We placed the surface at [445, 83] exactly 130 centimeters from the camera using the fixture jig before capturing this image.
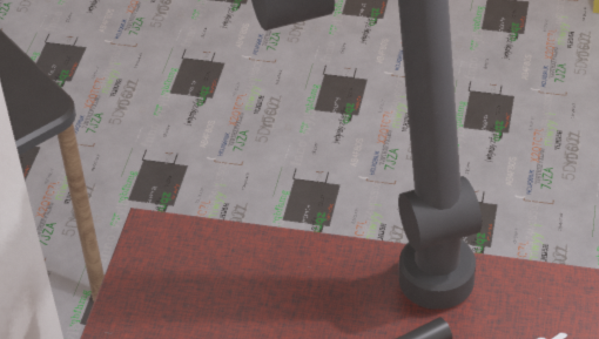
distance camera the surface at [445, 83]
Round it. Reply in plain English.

130 centimeters, as you mentioned.

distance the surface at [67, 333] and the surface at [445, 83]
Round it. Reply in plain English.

I get 149 centimeters.

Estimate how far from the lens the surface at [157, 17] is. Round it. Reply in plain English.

It's 323 centimeters away.

